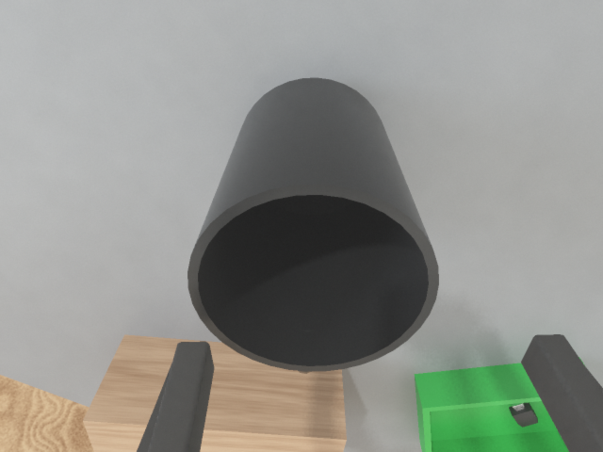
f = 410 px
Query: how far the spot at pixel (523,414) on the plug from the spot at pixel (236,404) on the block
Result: Approximately 21.7cm
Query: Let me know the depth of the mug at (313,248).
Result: Approximately 19.5cm
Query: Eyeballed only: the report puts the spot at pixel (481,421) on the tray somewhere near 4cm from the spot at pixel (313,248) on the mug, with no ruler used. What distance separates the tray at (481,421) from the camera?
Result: Approximately 32.7cm
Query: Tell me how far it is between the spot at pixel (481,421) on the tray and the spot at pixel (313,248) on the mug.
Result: Approximately 24.1cm
